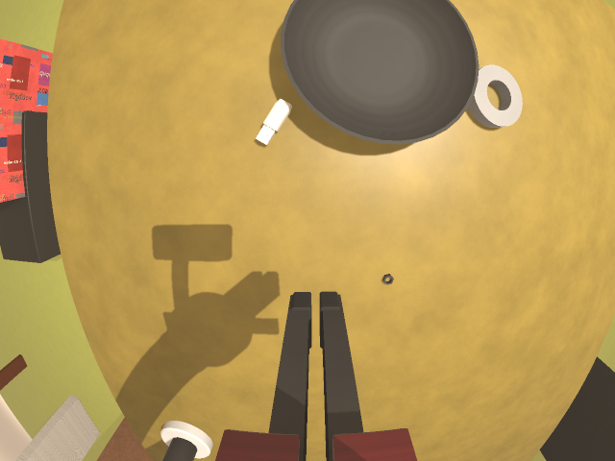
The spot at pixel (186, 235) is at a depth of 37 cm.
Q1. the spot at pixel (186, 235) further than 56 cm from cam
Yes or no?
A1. No.

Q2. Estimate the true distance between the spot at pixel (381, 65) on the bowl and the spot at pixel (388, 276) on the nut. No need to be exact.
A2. About 27 cm.

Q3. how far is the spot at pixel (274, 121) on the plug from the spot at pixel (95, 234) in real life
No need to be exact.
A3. About 34 cm.

